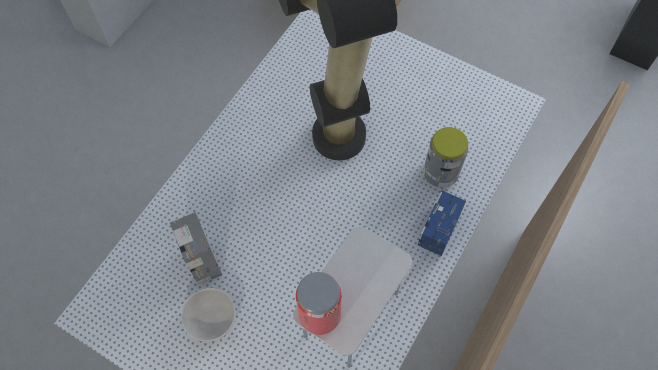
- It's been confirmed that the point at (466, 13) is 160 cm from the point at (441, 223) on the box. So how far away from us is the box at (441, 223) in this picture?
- around 153.2 cm
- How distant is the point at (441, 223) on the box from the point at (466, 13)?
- 160 cm
